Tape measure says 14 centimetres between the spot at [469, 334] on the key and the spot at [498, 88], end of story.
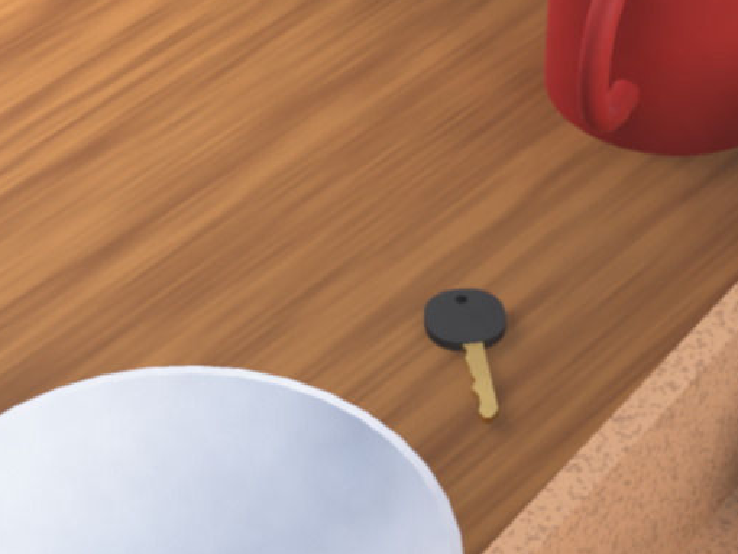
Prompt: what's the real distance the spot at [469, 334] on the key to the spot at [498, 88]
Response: 14 centimetres.

